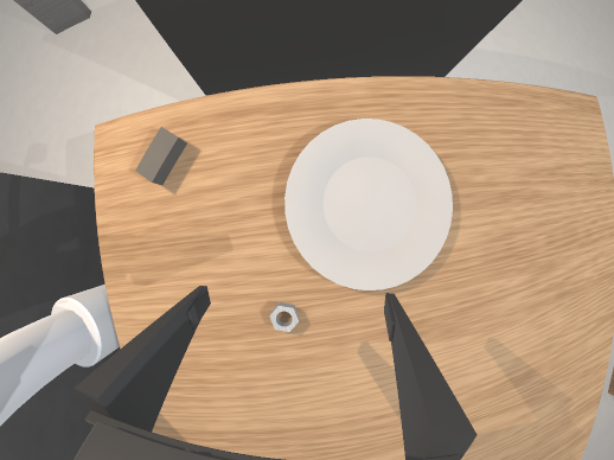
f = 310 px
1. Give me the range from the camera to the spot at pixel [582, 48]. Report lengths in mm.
1121 mm.
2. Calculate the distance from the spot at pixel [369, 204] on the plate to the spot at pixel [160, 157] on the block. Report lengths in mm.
215 mm.
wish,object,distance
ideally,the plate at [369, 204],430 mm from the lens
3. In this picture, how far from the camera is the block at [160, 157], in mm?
275 mm.
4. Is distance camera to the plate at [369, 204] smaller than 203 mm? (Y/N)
N.
